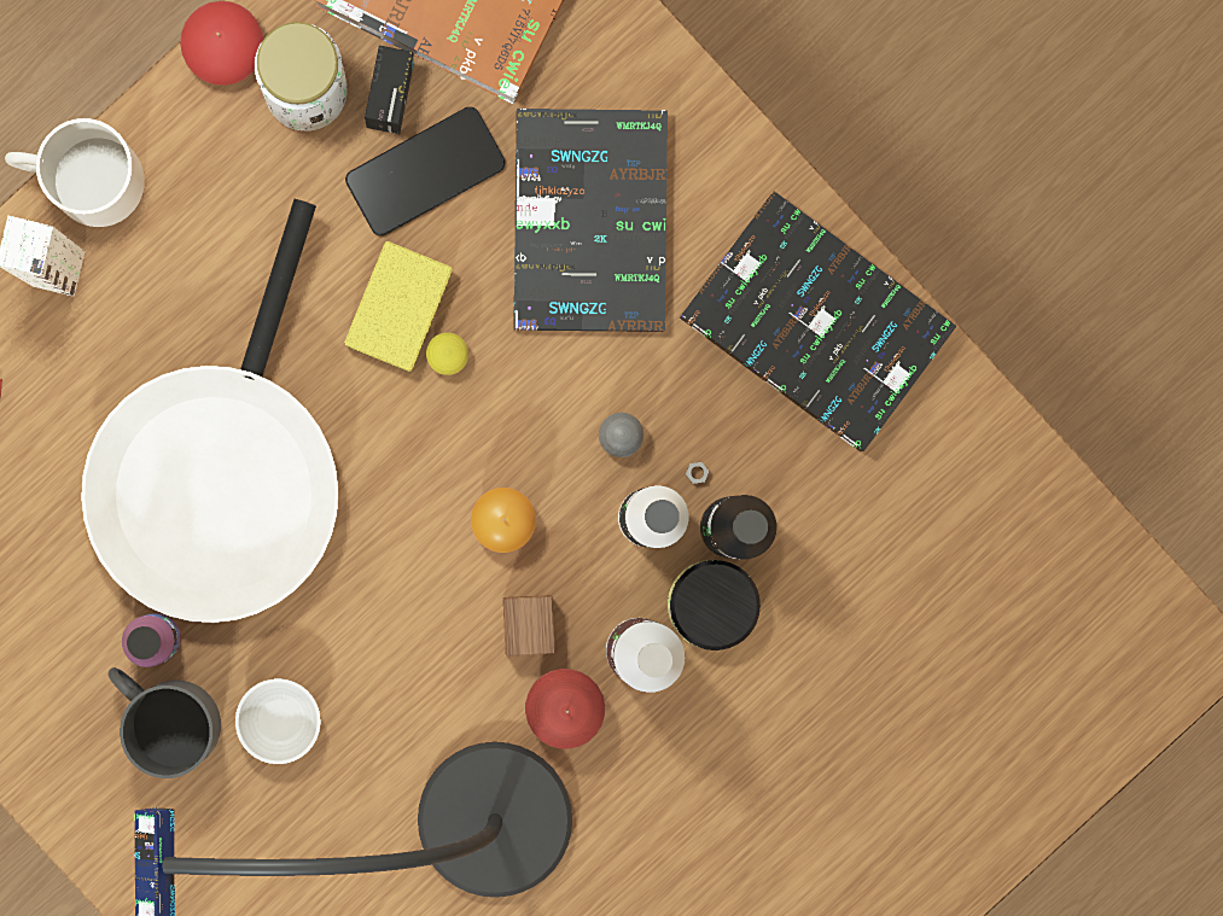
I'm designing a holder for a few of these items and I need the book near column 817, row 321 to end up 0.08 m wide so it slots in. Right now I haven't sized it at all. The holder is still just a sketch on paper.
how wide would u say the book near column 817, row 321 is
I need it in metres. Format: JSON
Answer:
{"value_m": 0.15}
